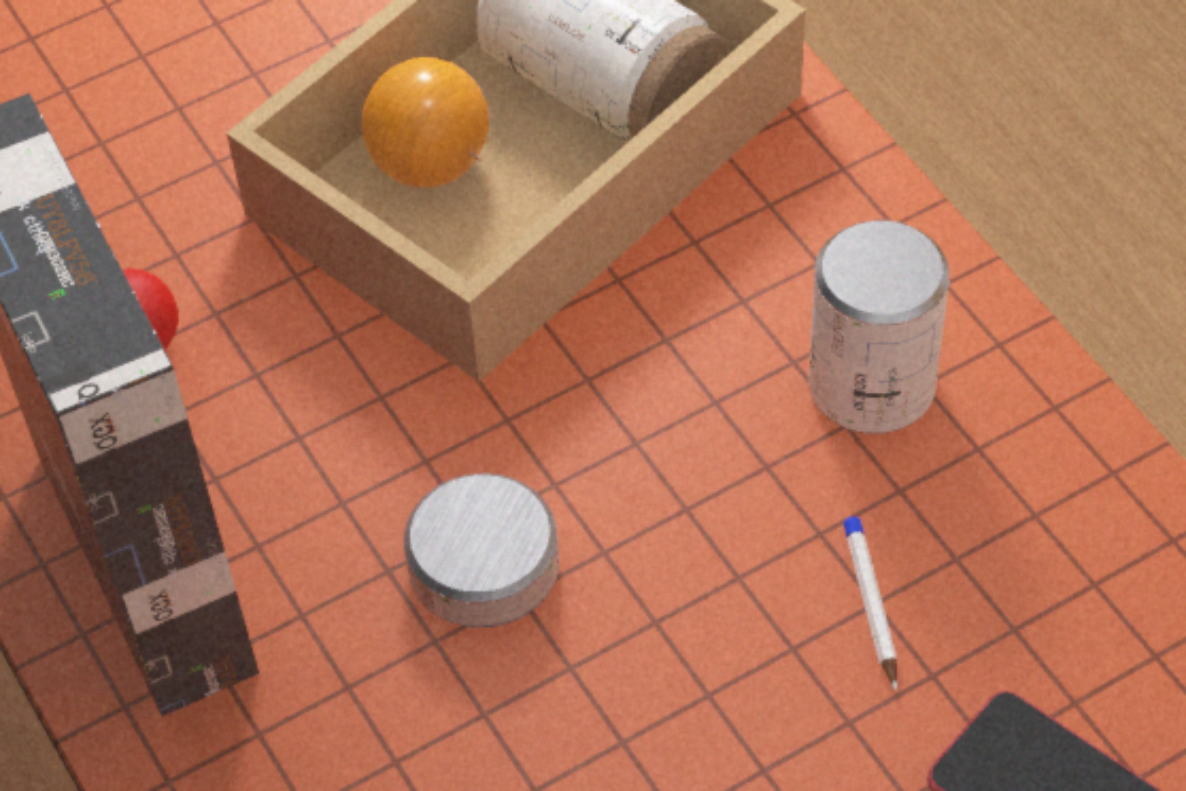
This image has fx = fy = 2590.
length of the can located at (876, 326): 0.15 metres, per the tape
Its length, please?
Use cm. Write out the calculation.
True span ~ 15.0 cm (from the question)
There's nothing to calculate: the length is 15.0 cm.
